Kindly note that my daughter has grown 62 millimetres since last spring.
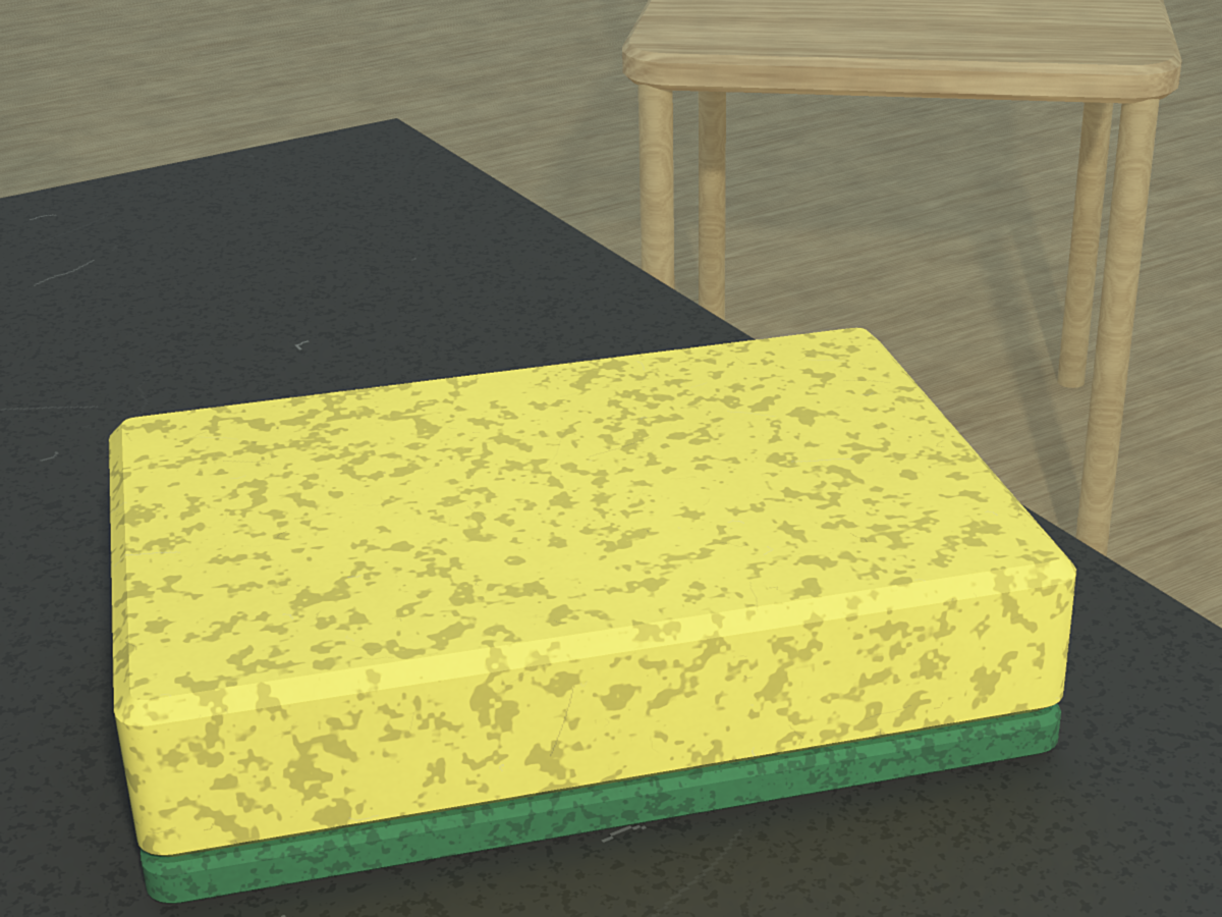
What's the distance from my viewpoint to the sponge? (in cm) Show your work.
Real span ≈ 11.1 cm
Endpoints: (114, 667), (1026, 509)
Apparent span = √((1026 − 114)² + (667 − 509)²) = 926 px
Focal length ≈ 1920 px
Depth = focal length × real span ÷ apparent span = 1920 × 11.1 ÷ 926 = 23.0 cm
